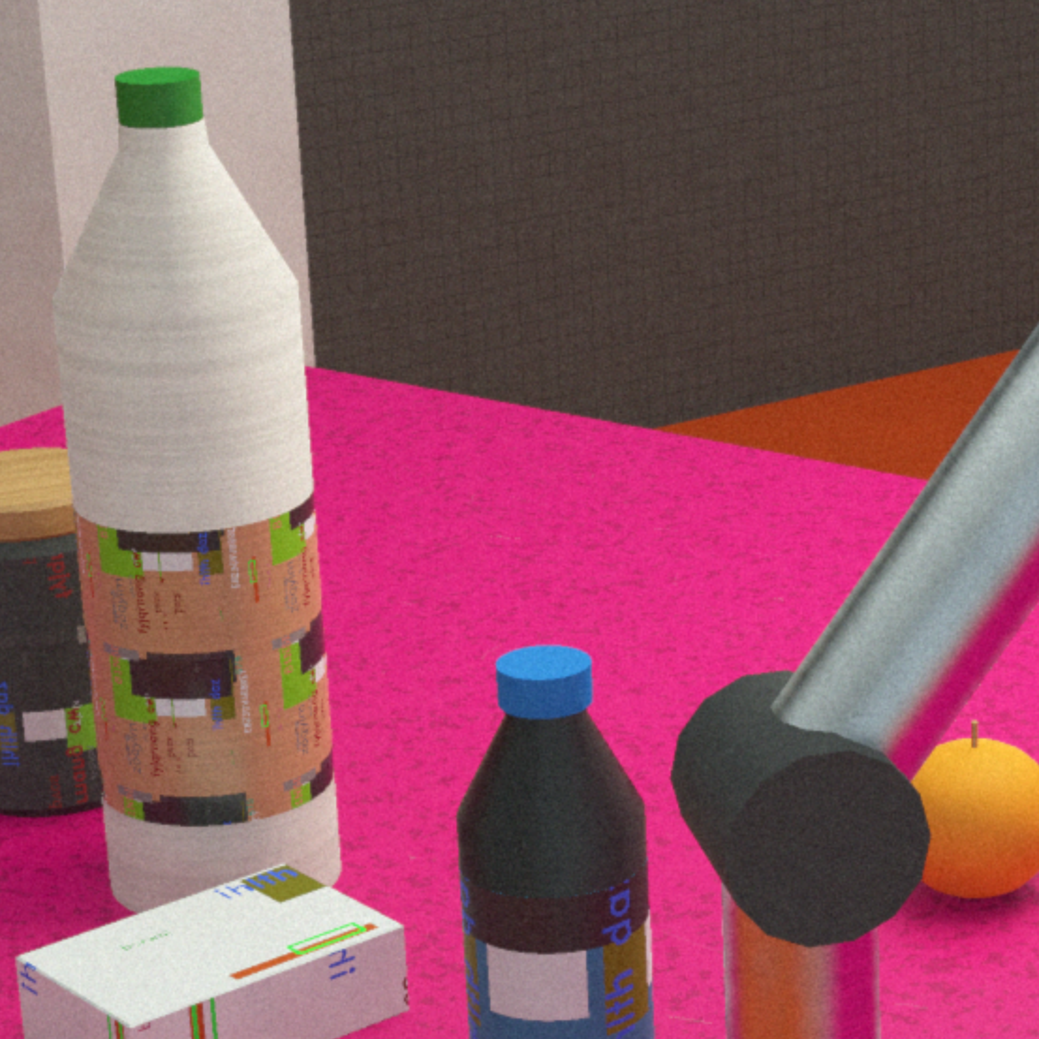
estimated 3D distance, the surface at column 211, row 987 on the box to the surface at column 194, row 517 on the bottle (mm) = 177
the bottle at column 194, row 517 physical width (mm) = 86
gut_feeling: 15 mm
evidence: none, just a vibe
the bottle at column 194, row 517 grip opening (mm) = 86
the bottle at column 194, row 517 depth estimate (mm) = 1256
